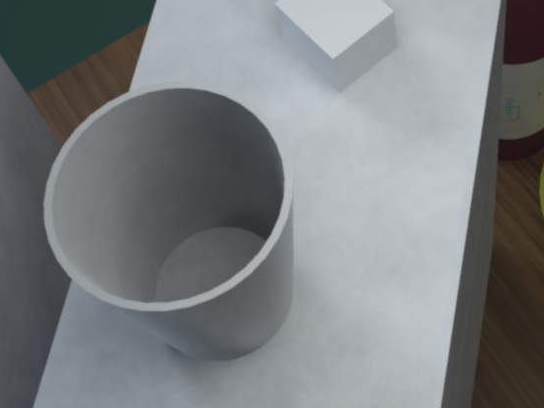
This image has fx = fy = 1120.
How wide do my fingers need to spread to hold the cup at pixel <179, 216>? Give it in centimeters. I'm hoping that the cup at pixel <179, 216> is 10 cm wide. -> 9
